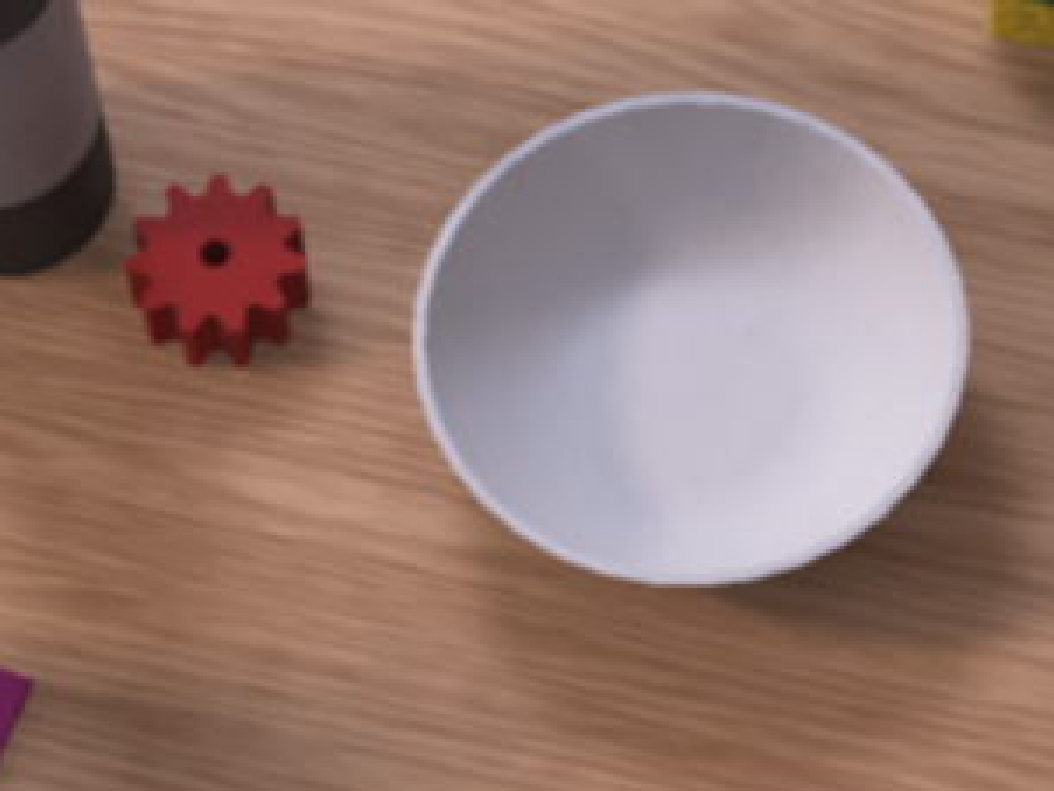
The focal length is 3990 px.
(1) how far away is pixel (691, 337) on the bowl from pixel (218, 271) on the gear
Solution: approximately 12.9cm
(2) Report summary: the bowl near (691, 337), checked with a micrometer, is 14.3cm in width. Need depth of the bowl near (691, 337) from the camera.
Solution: approximately 107.8cm
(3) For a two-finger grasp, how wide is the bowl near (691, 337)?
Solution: 14.3cm
